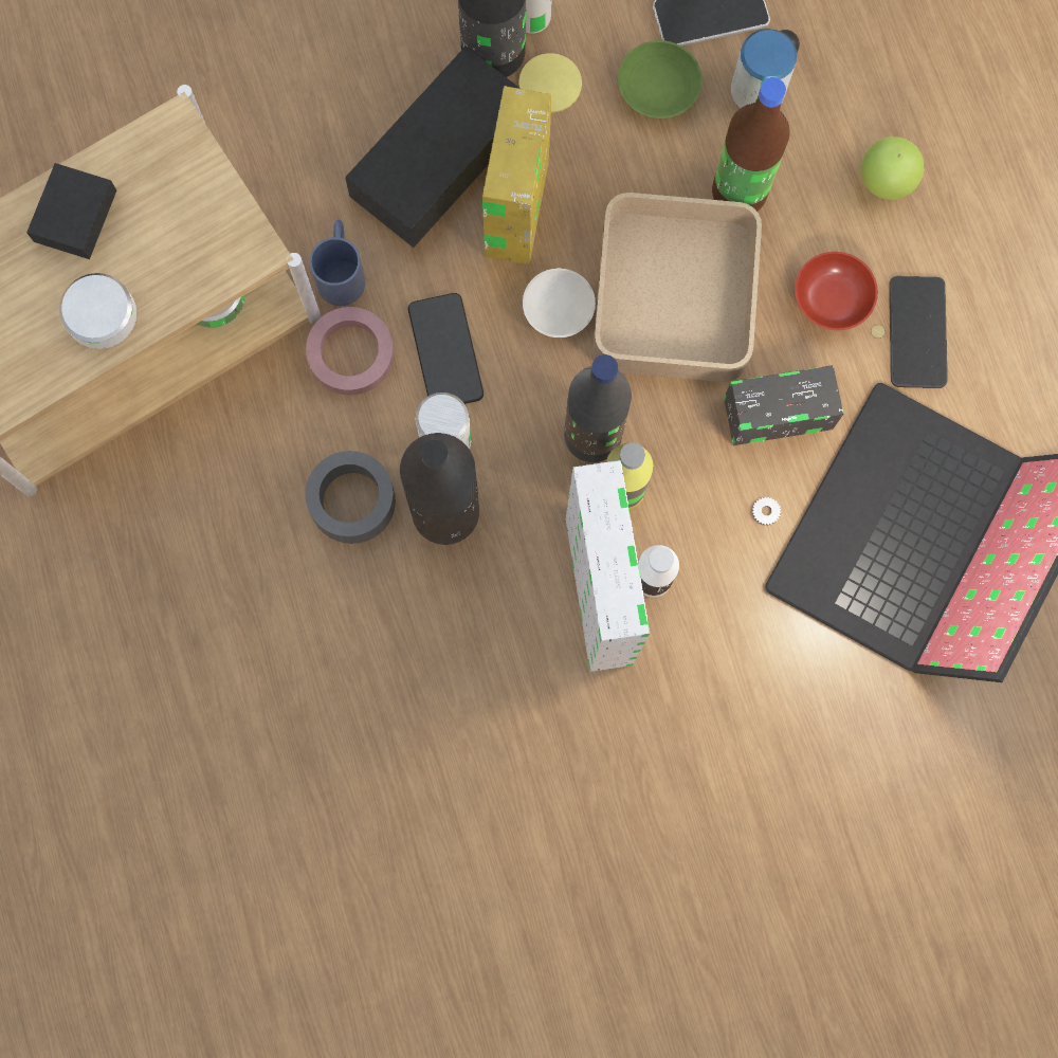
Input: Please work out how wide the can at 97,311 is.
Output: 0.08 meters
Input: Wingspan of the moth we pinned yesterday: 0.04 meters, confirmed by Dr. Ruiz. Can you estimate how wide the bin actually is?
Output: 0.21 meters
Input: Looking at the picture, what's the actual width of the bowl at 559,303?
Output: 0.09 meters
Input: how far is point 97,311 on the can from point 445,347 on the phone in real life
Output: 0.47 meters
